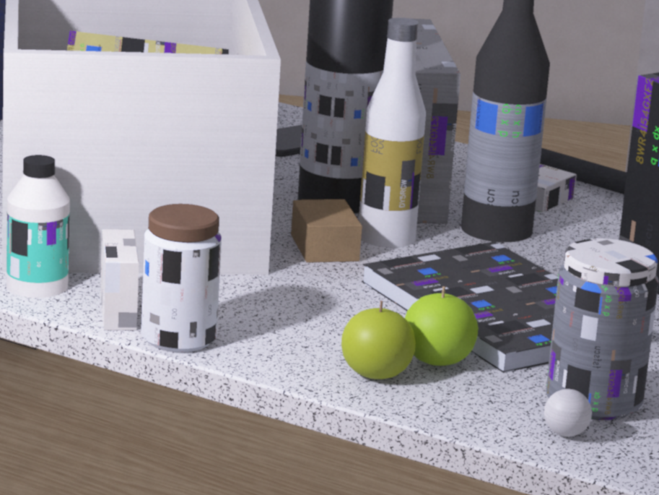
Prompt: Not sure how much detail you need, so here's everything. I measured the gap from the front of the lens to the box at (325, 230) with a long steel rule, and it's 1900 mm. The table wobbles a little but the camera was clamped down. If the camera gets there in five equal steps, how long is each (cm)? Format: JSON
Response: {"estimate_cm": 38}

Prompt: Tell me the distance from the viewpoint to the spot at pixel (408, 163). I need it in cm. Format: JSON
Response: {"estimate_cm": 193}

